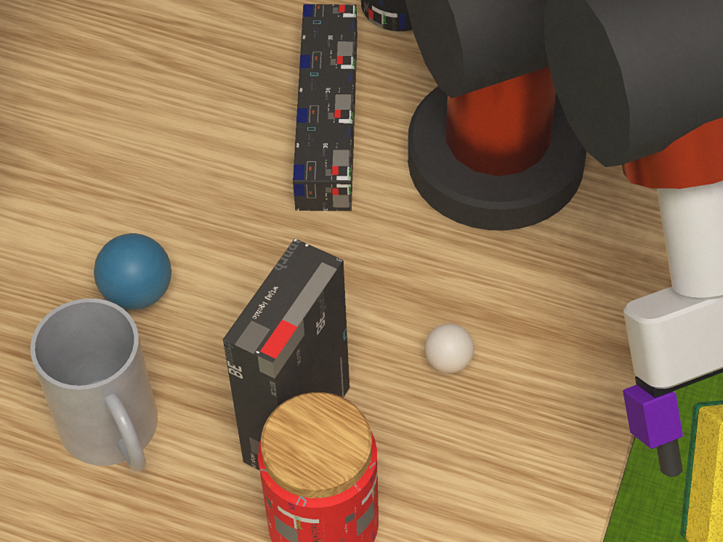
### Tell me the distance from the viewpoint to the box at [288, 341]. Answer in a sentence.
The depth is 102 centimeters.

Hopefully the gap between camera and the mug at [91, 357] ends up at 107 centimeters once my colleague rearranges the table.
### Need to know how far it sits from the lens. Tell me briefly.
117 centimeters or so.

